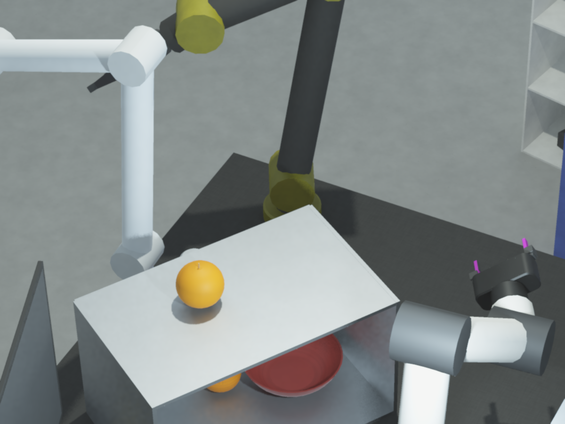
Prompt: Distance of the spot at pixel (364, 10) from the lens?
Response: Roughly 586 centimeters

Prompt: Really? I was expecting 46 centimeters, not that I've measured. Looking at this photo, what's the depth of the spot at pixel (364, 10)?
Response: Roughly 586 centimeters

